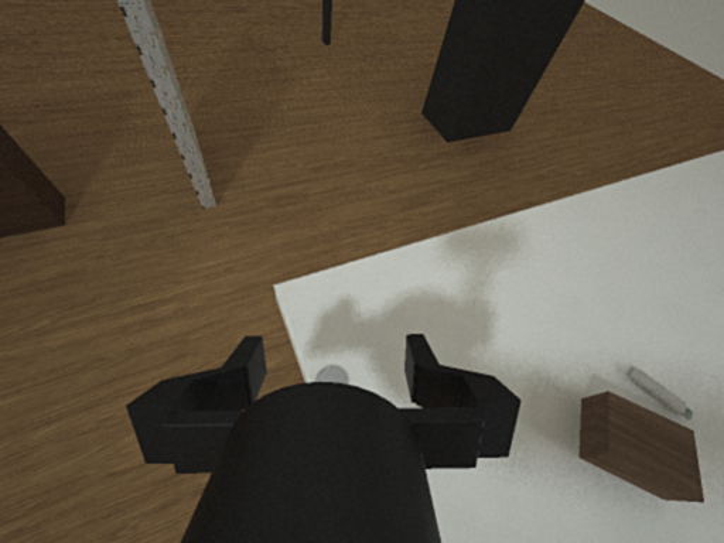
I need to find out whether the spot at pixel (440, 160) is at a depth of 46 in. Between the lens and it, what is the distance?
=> 71.2 in
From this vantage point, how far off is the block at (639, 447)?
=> 7.5 in
